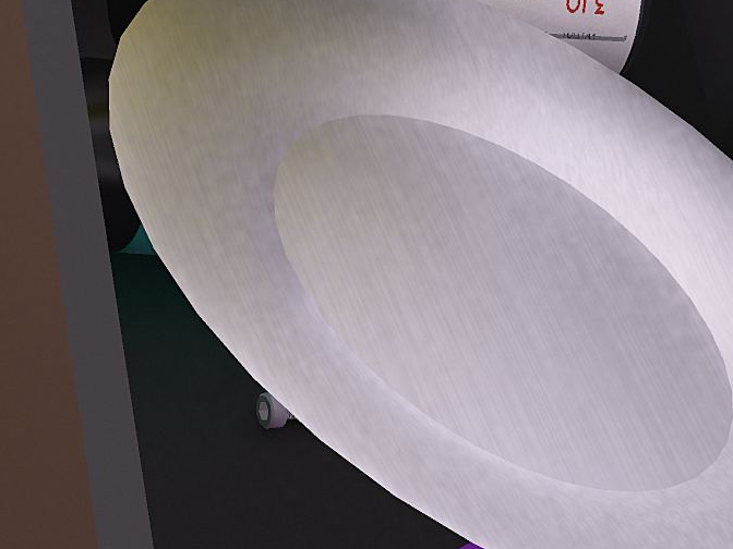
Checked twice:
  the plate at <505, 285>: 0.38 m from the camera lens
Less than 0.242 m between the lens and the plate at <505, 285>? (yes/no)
no
